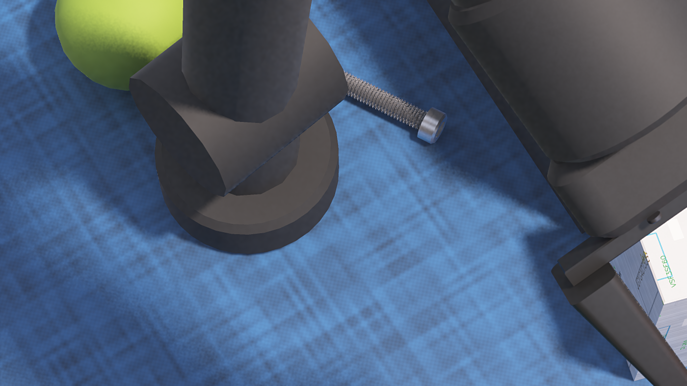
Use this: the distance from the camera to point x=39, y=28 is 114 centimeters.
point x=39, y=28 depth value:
114 centimeters.
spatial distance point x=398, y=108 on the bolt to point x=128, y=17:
16 centimeters.
